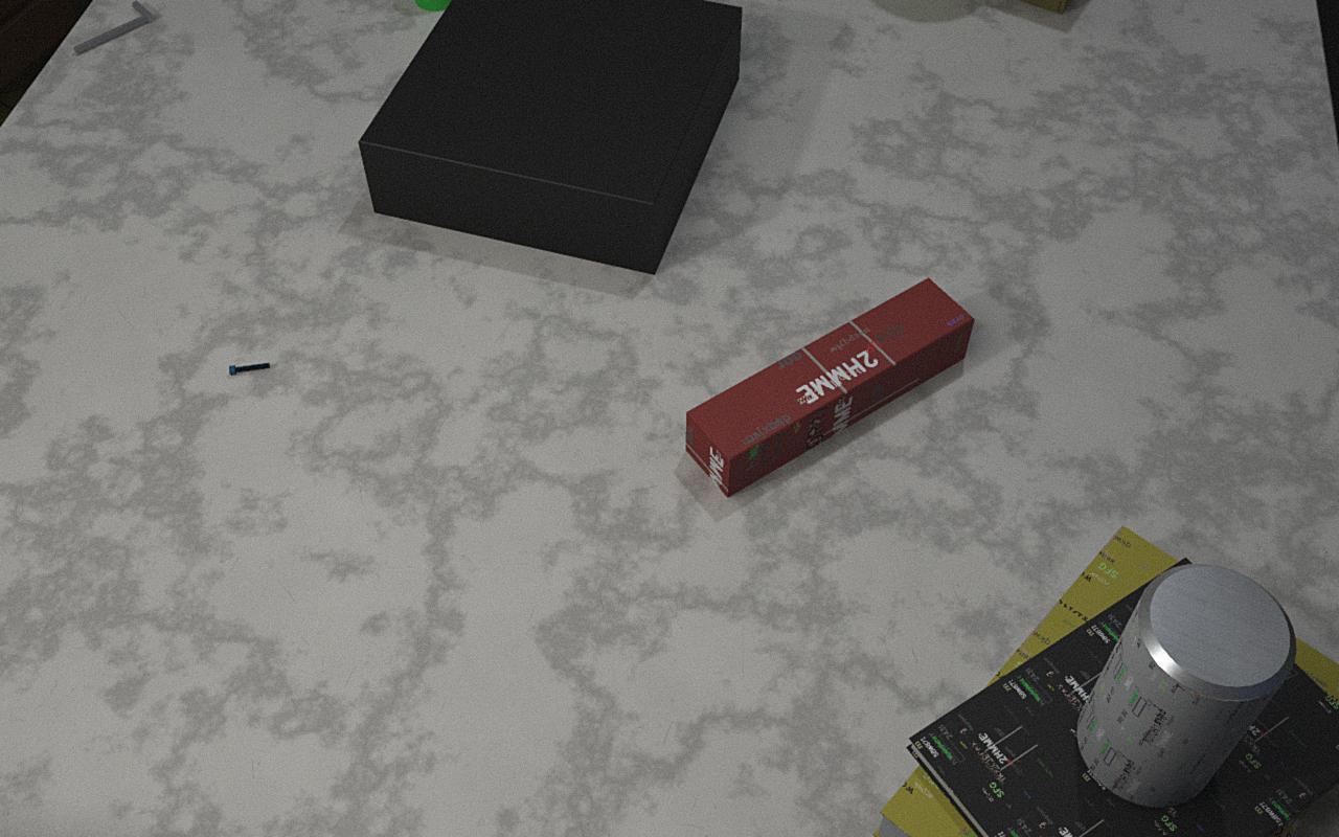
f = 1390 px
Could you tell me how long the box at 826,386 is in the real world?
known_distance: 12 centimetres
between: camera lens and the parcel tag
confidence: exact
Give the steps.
Depth ≈ 85.1 cm
Edges: (696, 461), (959, 306)
Apparent span = √((959 - 696)² + (461 - 306)²) = 305 px
True span = depth × apparent span / focal length = 85.1 × 305 / 1390 = 18.7 cm
